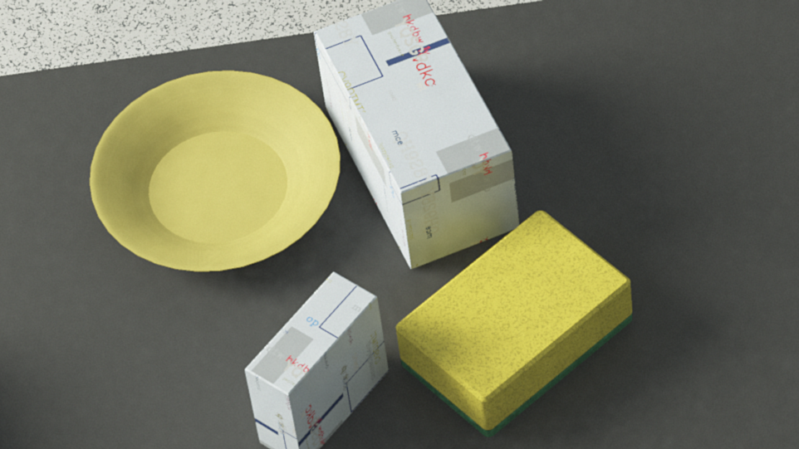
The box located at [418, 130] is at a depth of 2.23 m.
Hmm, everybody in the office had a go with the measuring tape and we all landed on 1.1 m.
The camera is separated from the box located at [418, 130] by 1.1 m.
